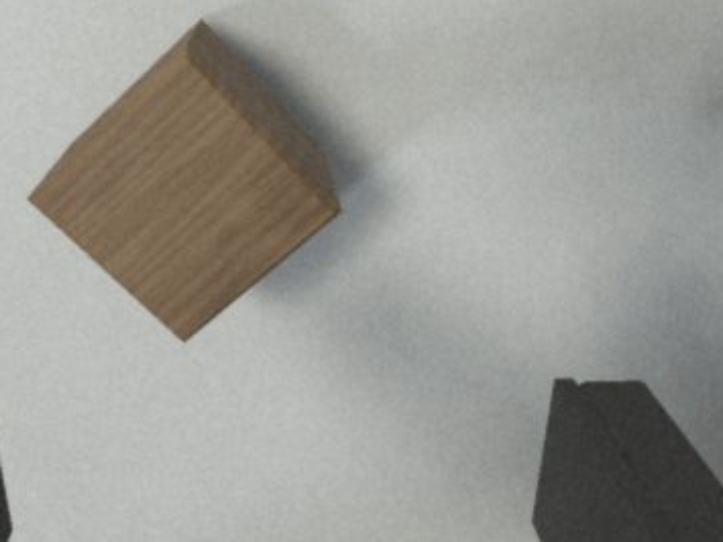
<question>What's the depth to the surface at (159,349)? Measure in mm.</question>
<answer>203 millimeters</answer>
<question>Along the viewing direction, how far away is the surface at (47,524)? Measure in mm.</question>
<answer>222 millimeters</answer>
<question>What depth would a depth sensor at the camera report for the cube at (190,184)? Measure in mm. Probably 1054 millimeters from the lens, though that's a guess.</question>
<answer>143 millimeters</answer>
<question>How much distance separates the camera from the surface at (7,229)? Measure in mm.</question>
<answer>185 millimeters</answer>
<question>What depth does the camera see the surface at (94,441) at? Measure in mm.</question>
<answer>212 millimeters</answer>
